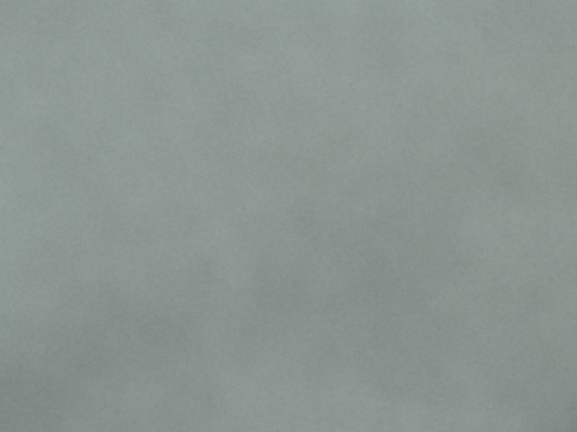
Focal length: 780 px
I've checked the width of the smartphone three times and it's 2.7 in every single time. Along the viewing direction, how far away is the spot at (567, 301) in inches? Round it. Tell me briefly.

That's 6 in.

